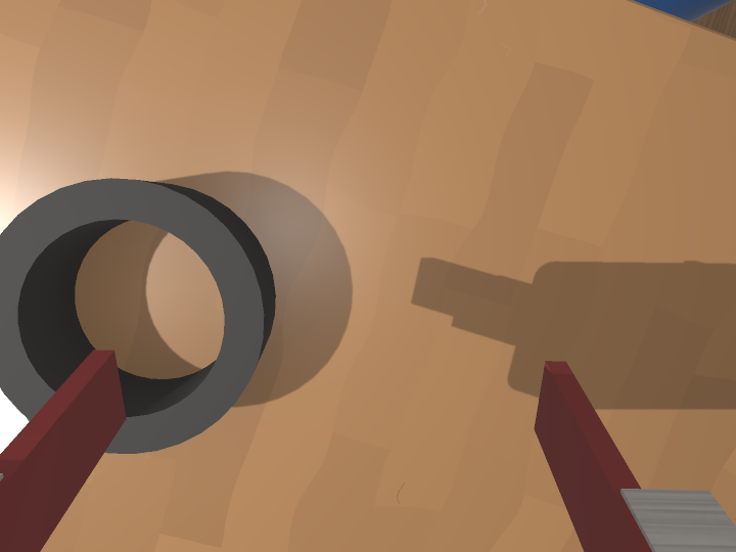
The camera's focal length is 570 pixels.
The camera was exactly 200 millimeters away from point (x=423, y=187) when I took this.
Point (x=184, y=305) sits 200 millimeters from the camera.
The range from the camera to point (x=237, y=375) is 167 millimeters.
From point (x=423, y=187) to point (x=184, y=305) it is 93 millimeters.
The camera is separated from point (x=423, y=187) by 200 millimeters.
